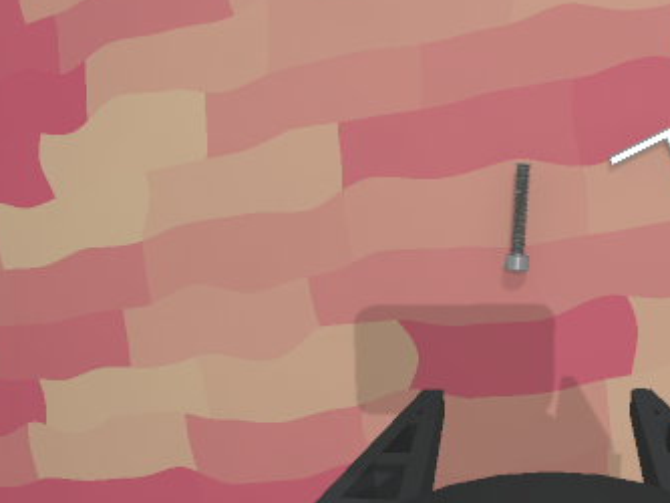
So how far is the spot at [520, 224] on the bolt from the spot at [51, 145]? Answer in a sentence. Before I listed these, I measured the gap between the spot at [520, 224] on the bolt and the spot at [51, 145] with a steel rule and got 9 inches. Measured point to point, the spot at [520, 224] on the bolt and the spot at [51, 145] are 9 inches apart.
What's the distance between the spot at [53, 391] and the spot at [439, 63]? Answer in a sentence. Taking depth into account, the spot at [53, 391] and the spot at [439, 63] are 9.7 inches apart.
